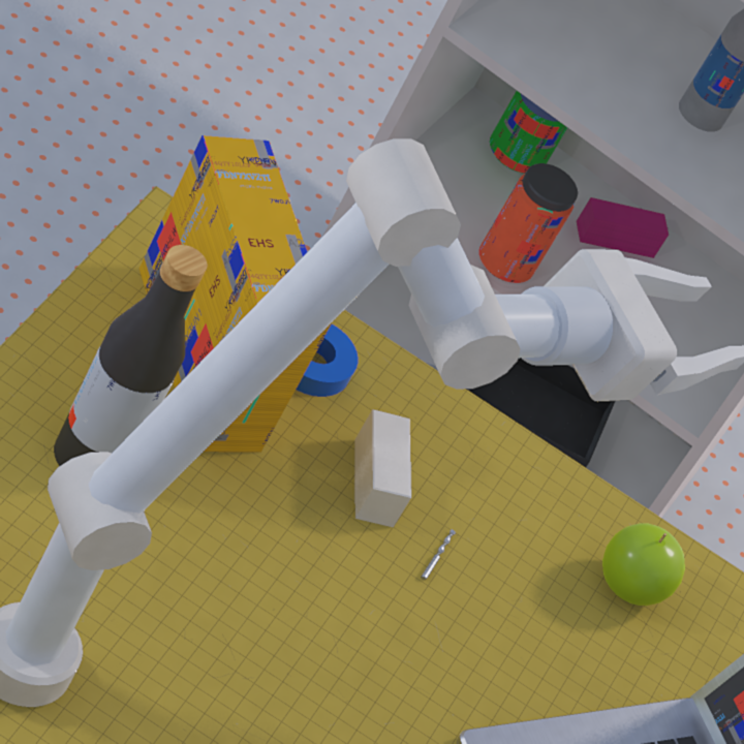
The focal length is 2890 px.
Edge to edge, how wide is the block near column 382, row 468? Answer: 5 centimeters
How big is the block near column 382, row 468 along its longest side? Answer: 9 centimeters
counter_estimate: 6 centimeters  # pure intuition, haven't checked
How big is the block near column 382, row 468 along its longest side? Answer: 9 centimeters
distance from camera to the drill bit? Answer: 233 centimeters
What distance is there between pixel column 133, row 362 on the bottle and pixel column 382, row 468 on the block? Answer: 26 centimeters
